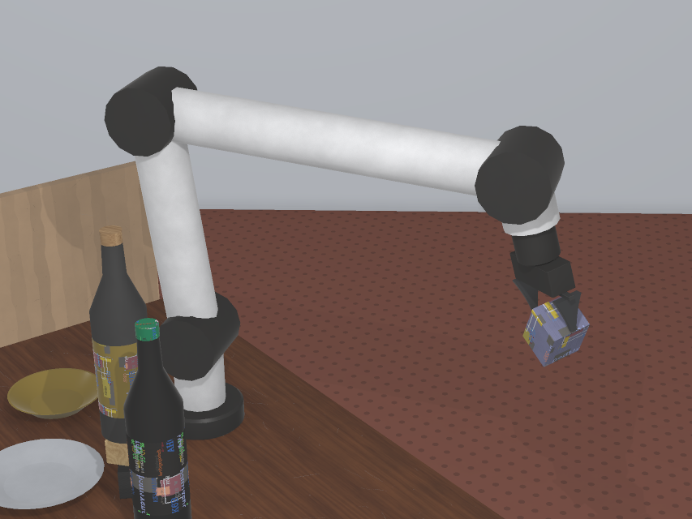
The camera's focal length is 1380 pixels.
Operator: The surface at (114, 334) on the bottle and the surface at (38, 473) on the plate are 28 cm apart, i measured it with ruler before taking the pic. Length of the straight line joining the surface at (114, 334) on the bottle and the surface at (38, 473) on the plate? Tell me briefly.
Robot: According to the information above, 28 cm.
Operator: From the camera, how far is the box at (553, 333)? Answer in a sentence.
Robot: That's 181 cm.
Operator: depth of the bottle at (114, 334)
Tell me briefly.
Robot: Depth: 181 cm.
